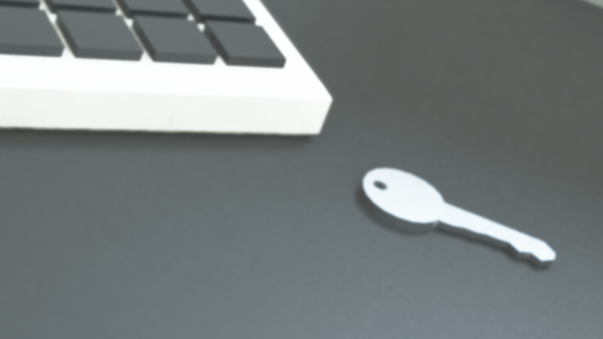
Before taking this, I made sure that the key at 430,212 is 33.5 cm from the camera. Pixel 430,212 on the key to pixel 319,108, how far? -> ~3.9 cm
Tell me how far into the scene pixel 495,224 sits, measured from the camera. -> ~34.1 cm
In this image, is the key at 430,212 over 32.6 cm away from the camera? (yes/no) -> yes
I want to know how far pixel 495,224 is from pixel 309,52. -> ~8.3 cm
